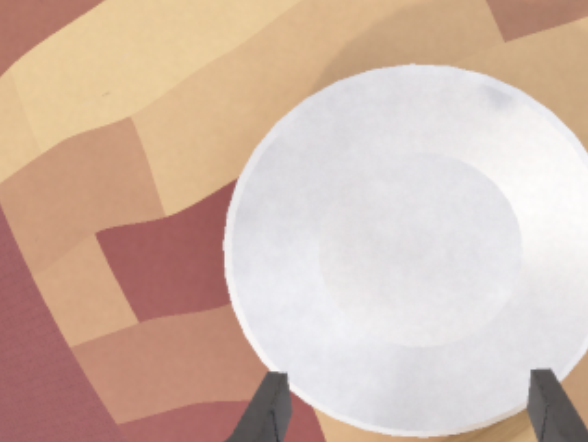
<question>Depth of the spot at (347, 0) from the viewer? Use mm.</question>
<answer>Approximately 183 millimeters.</answer>
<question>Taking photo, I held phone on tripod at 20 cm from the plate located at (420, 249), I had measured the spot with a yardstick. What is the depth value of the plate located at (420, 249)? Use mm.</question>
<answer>It's 200 millimeters.</answer>
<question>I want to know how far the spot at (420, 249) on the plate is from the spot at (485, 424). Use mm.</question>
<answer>It comes to 75 millimeters.</answer>
